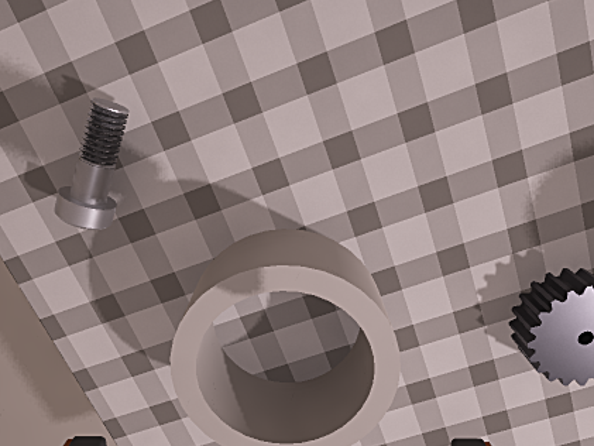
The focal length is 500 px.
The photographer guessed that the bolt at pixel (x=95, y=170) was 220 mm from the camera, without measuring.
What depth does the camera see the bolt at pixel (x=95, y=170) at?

213 mm

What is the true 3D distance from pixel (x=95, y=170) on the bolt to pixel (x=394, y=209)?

134 mm

